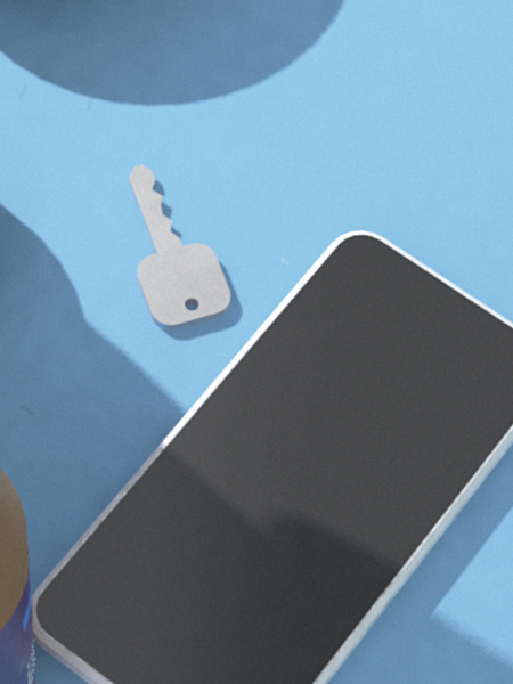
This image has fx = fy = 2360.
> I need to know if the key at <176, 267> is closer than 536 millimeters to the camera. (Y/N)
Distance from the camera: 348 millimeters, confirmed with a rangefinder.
Y
